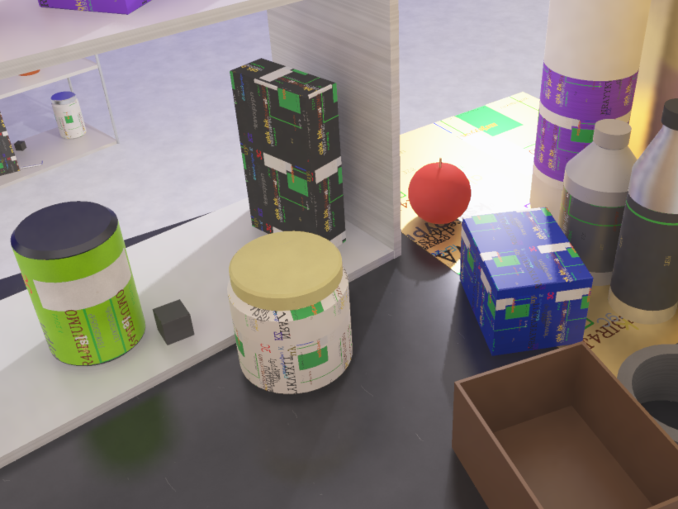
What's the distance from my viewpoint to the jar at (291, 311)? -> 0.541 m
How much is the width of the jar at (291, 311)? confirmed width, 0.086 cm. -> 0.086 cm can't be right. It looks like about 0.086 m.
